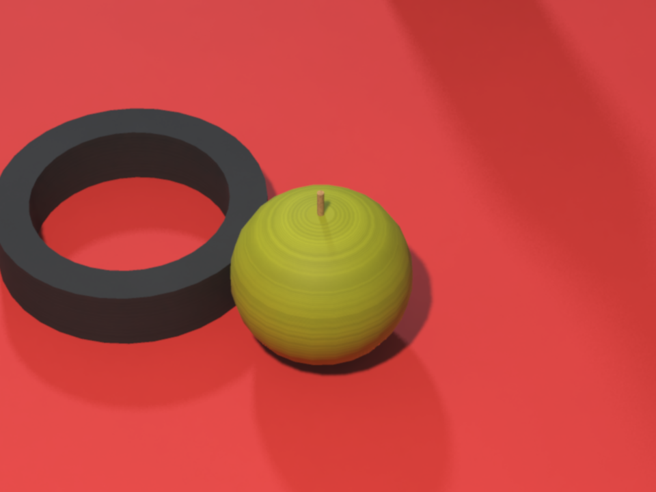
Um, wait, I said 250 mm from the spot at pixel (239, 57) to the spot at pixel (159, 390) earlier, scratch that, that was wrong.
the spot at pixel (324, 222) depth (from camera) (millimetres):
794
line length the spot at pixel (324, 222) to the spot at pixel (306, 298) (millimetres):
28
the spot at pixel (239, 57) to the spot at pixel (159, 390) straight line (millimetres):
189
